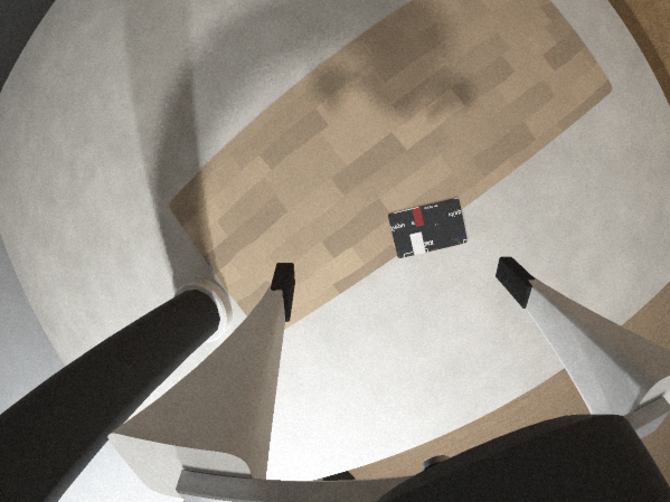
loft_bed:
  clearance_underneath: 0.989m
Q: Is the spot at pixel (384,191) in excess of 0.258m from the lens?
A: Yes.
